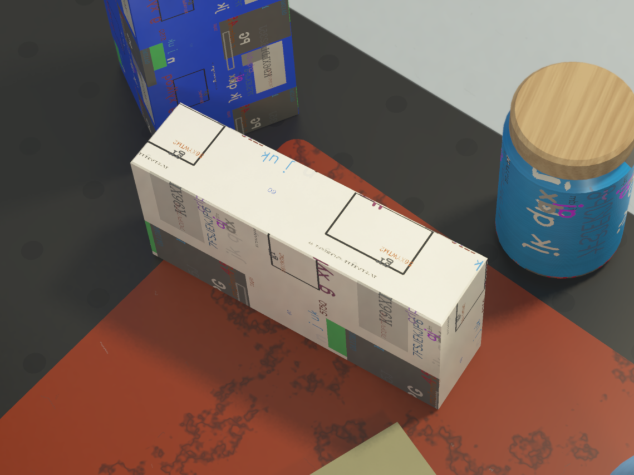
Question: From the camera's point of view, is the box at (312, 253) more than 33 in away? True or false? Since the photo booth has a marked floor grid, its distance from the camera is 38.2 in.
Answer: True

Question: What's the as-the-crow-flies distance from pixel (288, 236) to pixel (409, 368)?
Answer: 4.4 in

